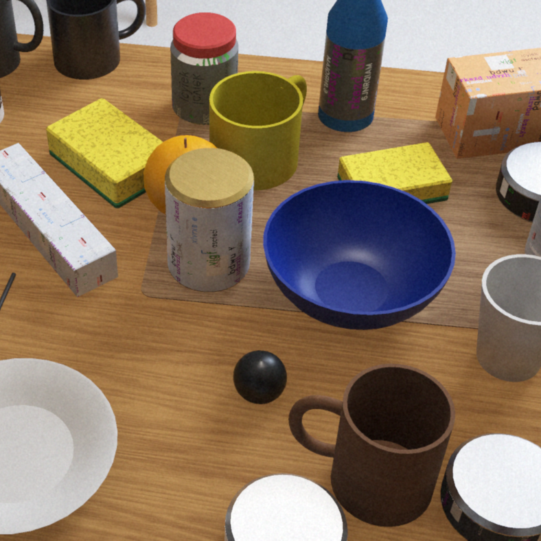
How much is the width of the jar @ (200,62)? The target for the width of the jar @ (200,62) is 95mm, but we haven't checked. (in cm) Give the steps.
Distance ≈ 104.1 cm
Opposite edges: (171, 68), (237, 68)
Size in pixels = 237 − 171 = 66 px
Focal length ≈ 1040 px
Actual size = distance × size in pixels / focal length = 104.1 × 66 / 1040 = 6.6 cm
